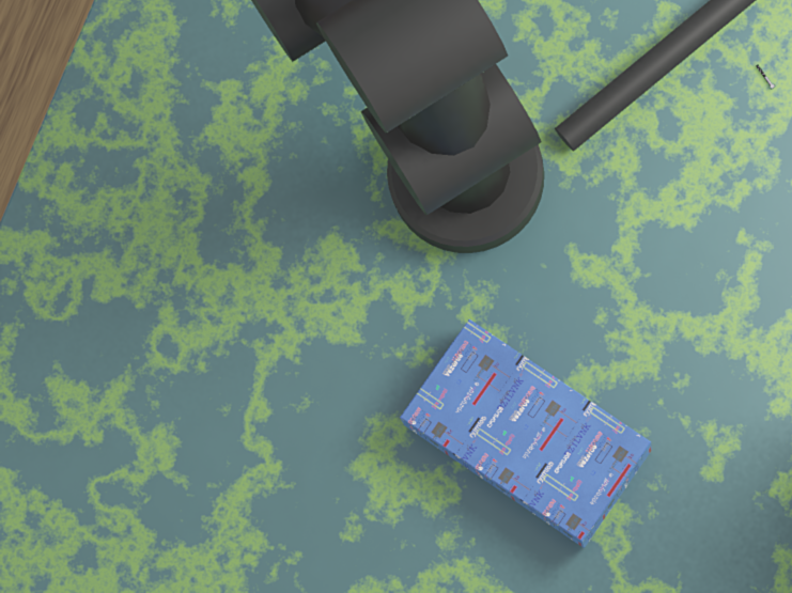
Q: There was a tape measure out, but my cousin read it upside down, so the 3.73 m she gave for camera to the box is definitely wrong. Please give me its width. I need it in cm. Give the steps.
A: Distance from the camera ≈ 300.6 cm
Edges: (491, 484), (561, 382)
Span in the image = √((561 − 491)² + (484 − 382)²) = 124 px
Focal length ≈ 3820 px
Actual span = distance from the camera × span in the image ÷ focal length = 300.6 × 124 ÷ 3820 = 9.8 cm
